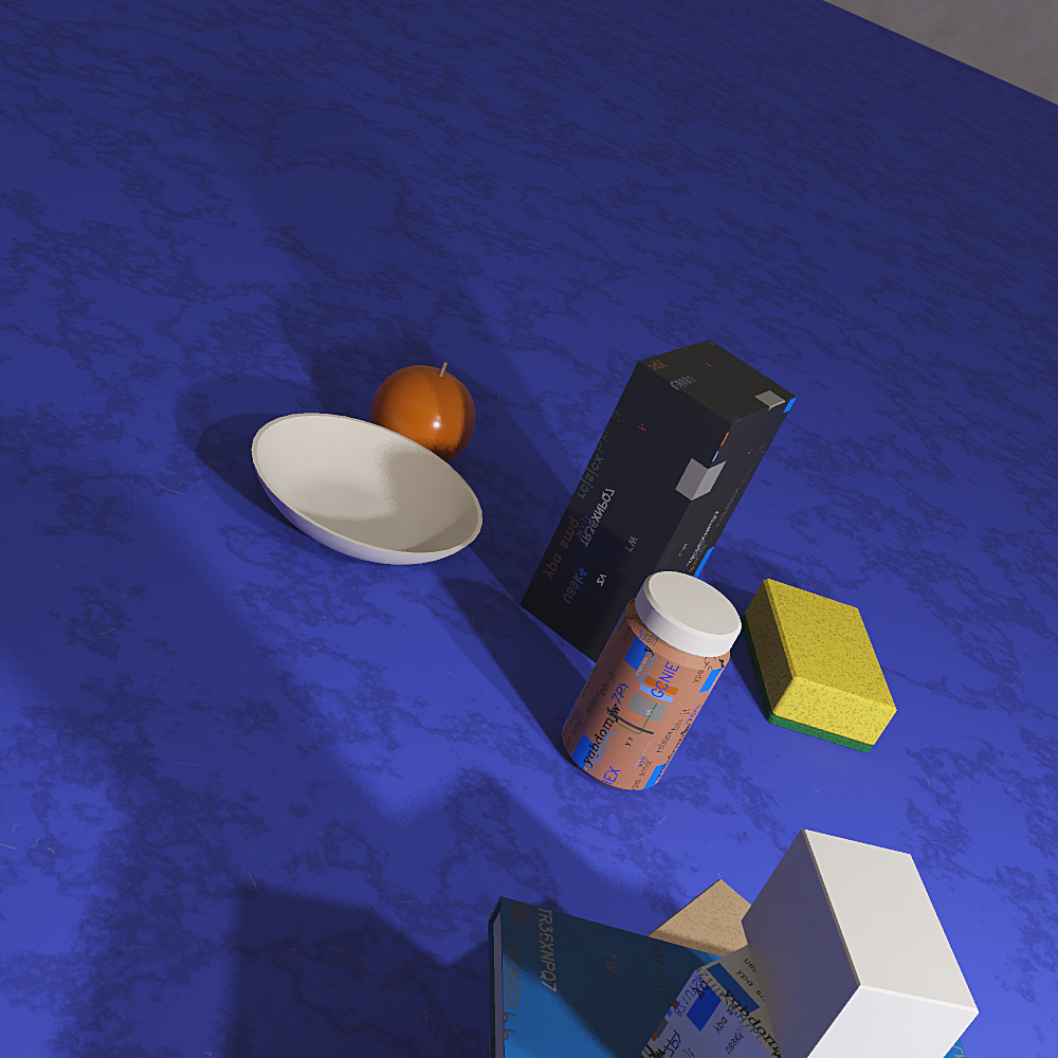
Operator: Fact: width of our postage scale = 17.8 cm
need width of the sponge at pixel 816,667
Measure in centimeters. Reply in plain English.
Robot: 9.7 cm, roughly.
